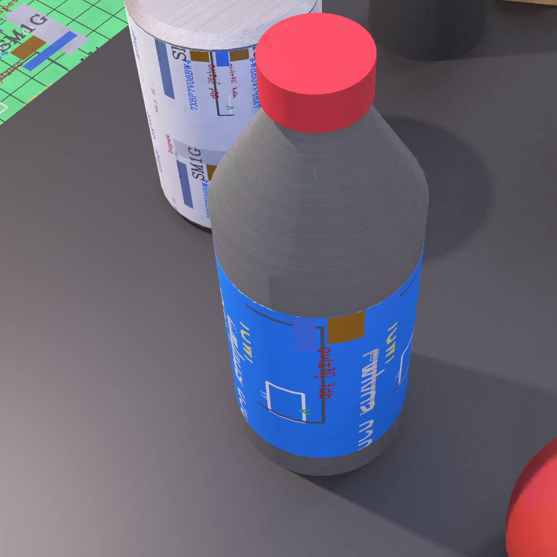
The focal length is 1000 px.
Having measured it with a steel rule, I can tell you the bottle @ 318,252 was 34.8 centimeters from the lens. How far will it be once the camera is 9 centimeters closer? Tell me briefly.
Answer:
Going by the figure you gave, it's 25.8 centimeters.
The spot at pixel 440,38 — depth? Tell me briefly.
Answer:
It's 63.4 centimeters away.
